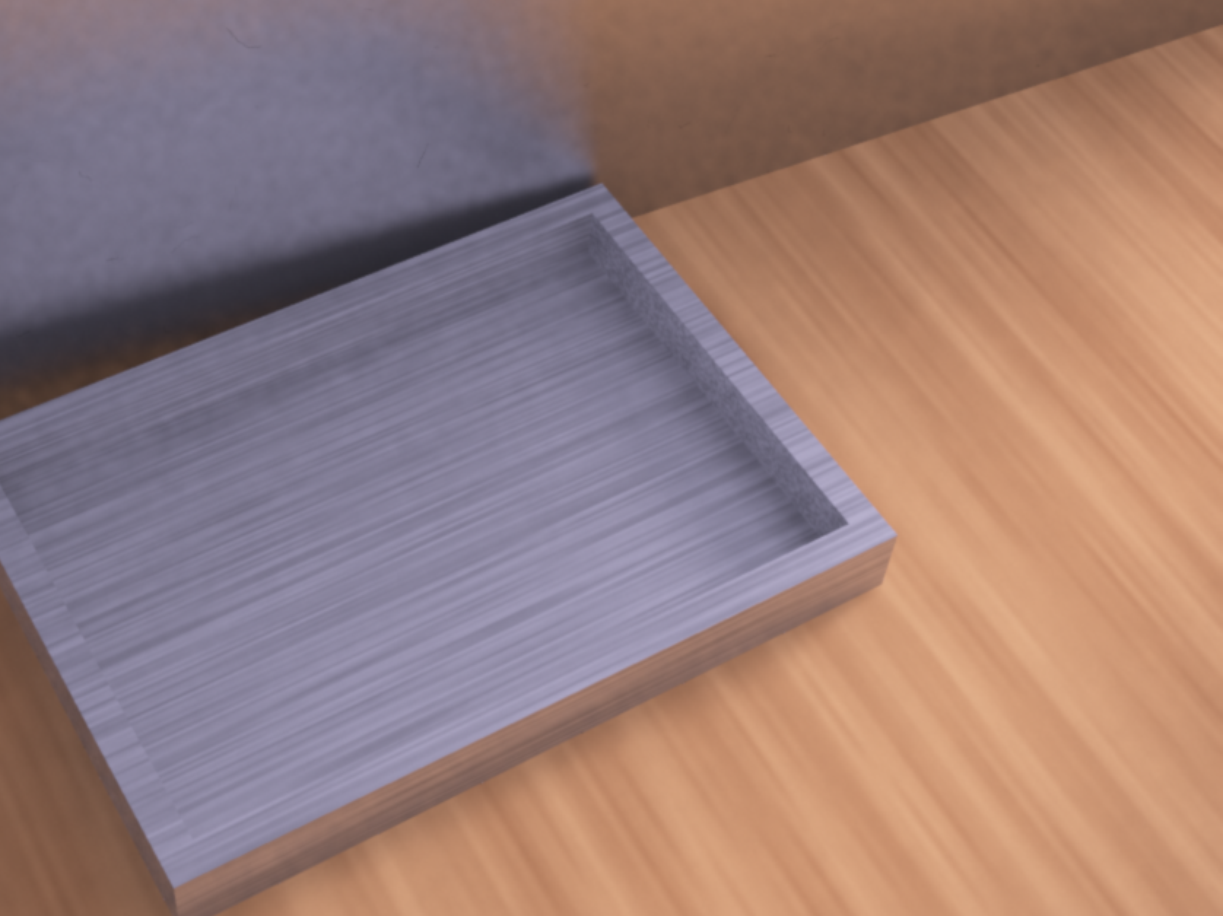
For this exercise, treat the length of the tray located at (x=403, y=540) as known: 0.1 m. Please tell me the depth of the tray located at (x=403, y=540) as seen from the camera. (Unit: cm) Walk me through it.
Physical size = 10.0 cm (from the question)
Endpoints: (55, 690), (741, 350)
Size in pixels = √((741 − 55)² + (690 − 350)²) = 766 px
Focal length ≈ 2160 px
Depth = focal length × physical size ÷ size in pixels = 2160 × 10.0 ÷ 766 = 28.2 cm
